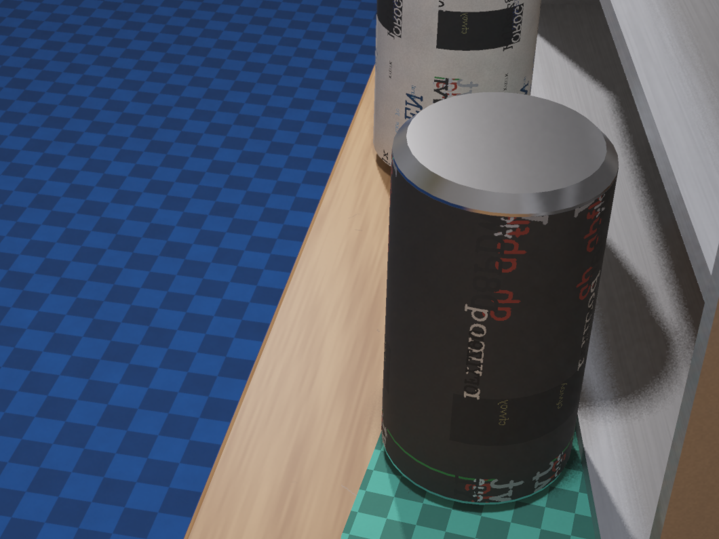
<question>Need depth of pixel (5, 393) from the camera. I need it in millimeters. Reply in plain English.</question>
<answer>Looks like 1657mm.</answer>
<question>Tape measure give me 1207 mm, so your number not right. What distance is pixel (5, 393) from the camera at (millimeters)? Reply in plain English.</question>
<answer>Depth: 1207mm.</answer>
